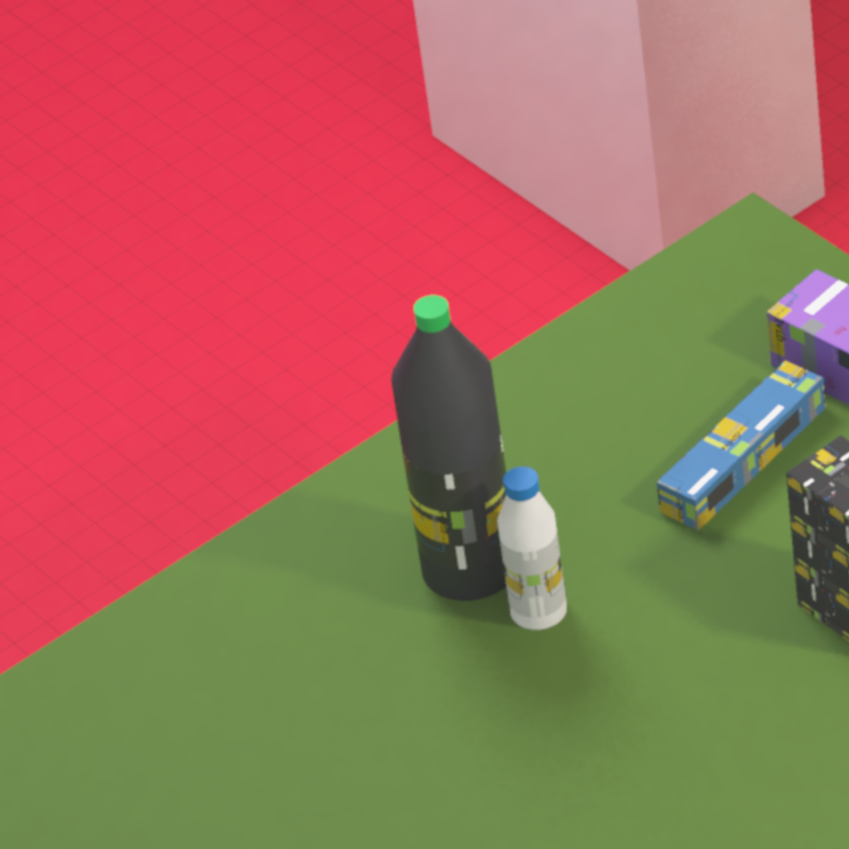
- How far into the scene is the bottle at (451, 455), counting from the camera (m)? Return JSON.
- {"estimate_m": 4.22}
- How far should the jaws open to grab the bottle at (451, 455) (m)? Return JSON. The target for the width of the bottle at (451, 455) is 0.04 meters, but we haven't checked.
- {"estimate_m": 0.09}
